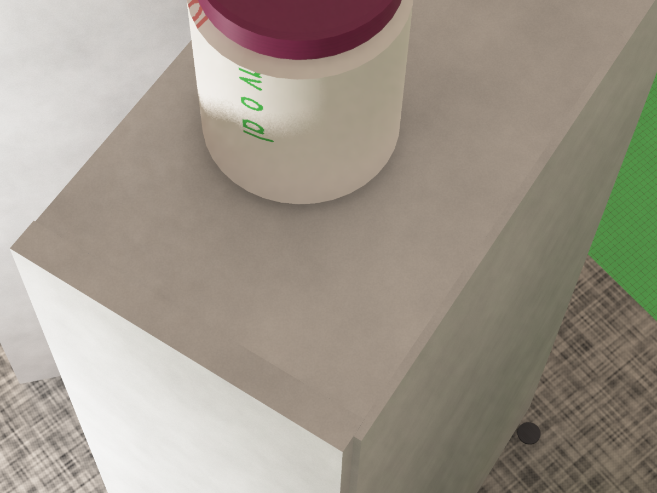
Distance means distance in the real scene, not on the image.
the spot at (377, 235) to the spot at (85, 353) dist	14.9 cm.
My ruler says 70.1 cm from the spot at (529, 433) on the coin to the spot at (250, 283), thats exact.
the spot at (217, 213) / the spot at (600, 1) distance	20.3 cm.
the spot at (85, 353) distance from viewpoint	61.3 cm.
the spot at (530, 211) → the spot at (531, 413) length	63.4 cm.
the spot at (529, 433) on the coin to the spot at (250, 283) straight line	70.1 cm.
